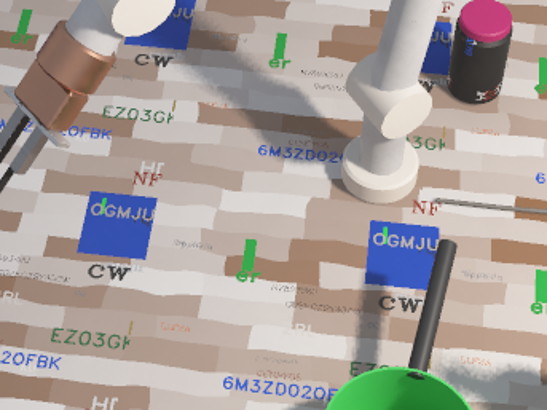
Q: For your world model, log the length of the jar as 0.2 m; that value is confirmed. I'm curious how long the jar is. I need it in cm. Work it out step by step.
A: Physical size ≈ 20.0 cm (given)
No estimate is needed, so the answer is 20.0 cm.
